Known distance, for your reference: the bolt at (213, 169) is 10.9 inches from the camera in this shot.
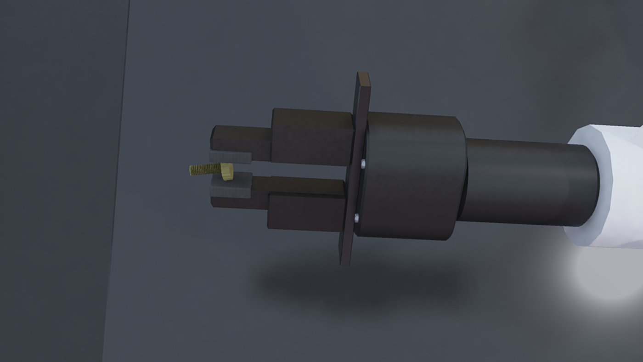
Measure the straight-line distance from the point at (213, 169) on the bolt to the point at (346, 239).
2.5 inches
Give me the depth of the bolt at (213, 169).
10.9 inches
